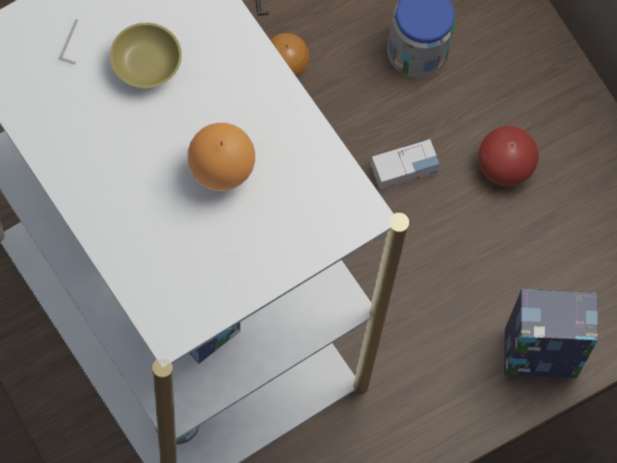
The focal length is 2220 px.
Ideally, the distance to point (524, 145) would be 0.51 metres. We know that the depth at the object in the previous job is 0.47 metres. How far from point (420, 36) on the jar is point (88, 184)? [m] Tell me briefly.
About 0.77 metres.
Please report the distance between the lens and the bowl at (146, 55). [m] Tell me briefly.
Roughly 2.41 metres.
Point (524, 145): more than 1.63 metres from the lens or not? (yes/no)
Yes.
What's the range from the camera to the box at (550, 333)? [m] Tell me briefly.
Approximately 2.81 metres.
